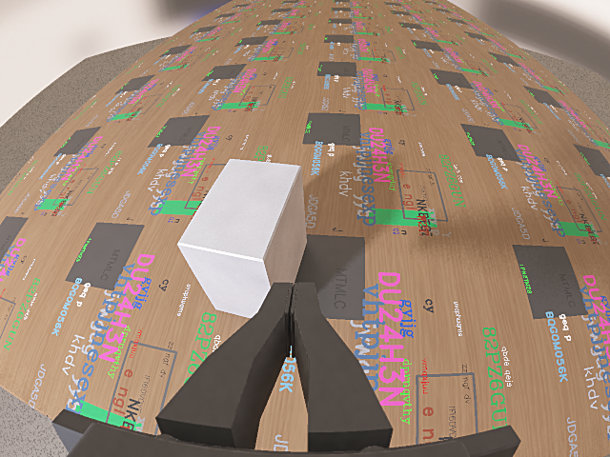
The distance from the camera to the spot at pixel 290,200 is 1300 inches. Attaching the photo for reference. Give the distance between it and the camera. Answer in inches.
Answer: That 1300 inches doesn't fit this picture. I'd estimate 7 inches.
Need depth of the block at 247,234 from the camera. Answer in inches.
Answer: About 6.2 inches
